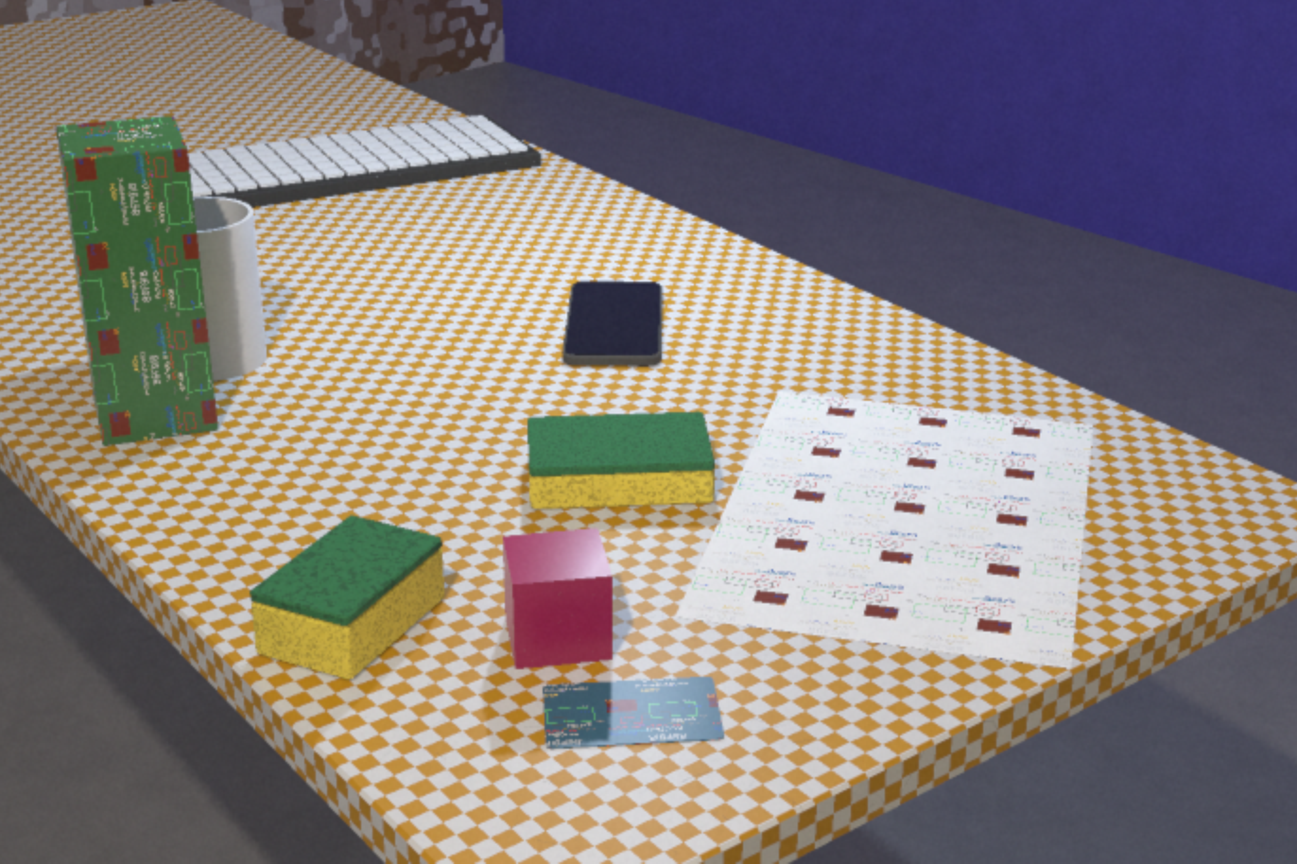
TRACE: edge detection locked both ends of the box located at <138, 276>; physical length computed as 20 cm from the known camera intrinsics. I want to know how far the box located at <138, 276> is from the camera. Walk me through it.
Real size ~ 20.0 cm (from the question)
Edge pixels: (119, 121), (162, 437)
Size in pixels = sqrt((162 - 119)**2 + (437 - 121)**2) = 319 px
Focal length ~ 1870 px
Depth = focal length * real size / size in pixels = 1870 * 20.0 / 319 = 117.2 cm
